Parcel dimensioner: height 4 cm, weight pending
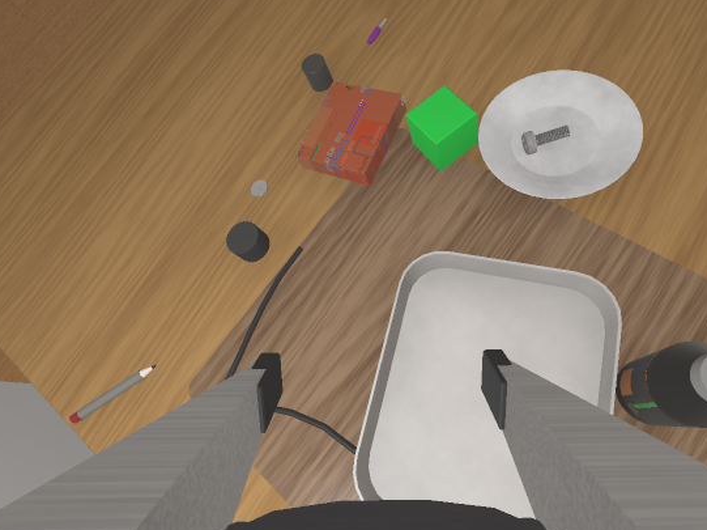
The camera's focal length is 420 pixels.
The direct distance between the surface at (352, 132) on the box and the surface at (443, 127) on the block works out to 11 cm.
